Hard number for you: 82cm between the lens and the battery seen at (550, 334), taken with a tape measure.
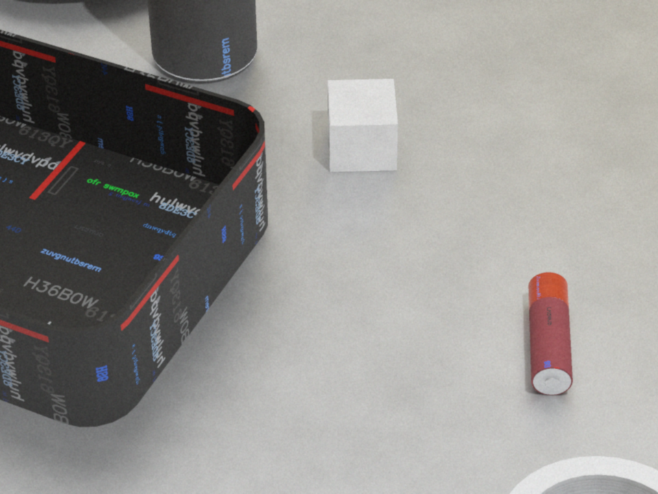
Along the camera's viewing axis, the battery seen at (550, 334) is 82cm out.
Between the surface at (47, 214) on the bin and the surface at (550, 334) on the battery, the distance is 25cm.
